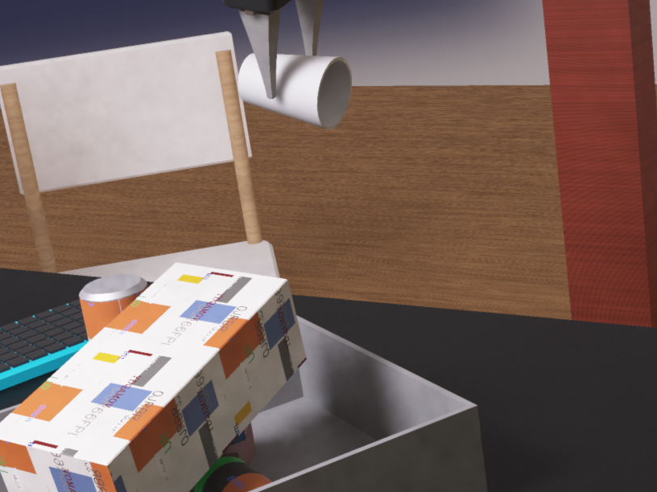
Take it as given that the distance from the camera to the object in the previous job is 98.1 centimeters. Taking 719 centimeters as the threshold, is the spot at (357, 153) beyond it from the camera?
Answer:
no
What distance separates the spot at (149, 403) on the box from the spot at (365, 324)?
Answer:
~46.6 centimeters
